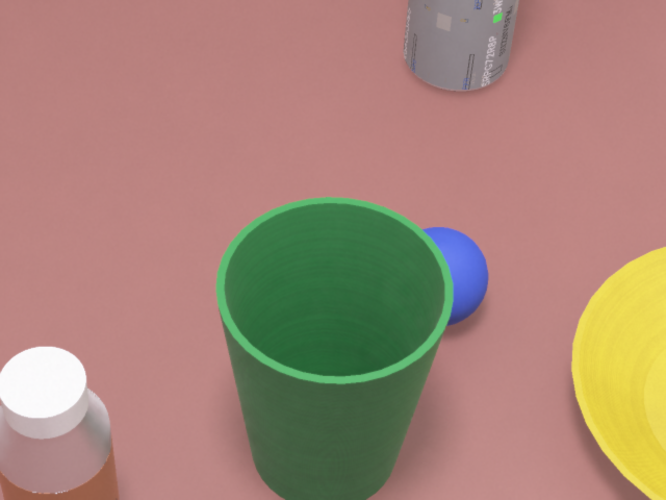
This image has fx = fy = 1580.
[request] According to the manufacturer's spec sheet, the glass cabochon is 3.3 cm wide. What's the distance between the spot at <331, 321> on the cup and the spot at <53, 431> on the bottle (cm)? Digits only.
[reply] 13.5
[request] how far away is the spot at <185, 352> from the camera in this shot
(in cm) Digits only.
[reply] 67.5
